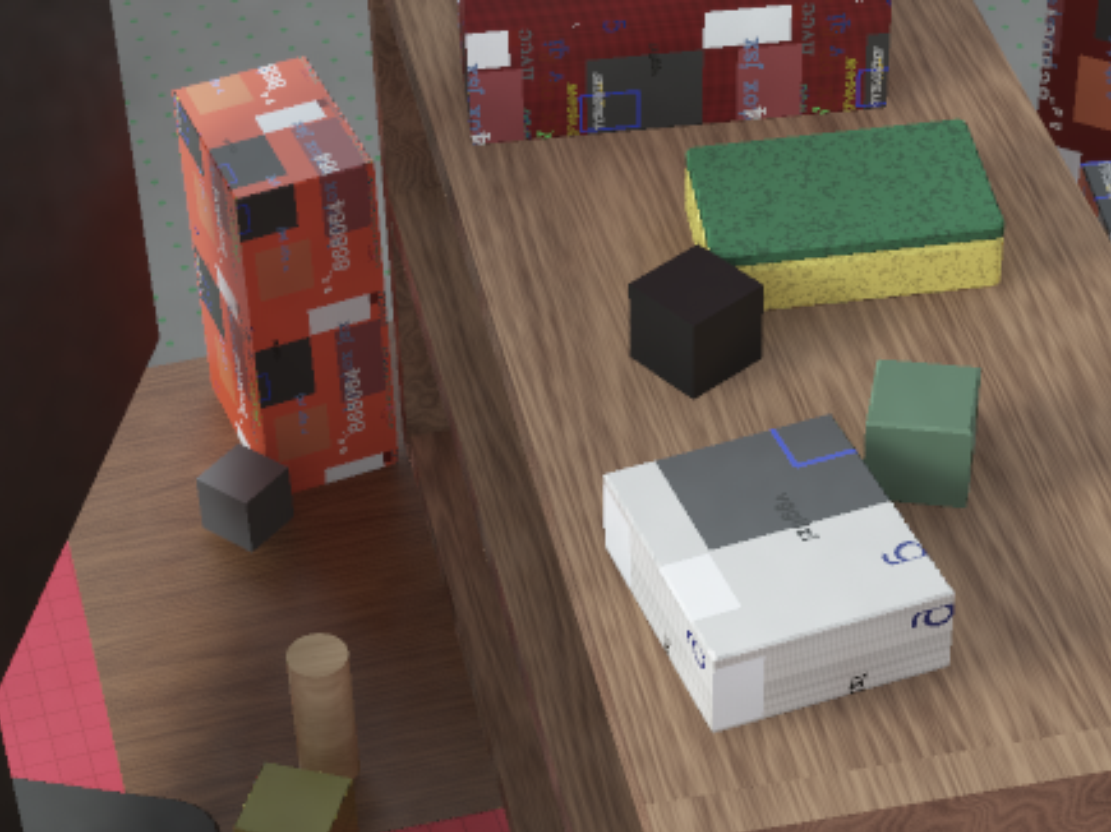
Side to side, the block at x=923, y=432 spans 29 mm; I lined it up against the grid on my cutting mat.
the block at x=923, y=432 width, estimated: 29 mm
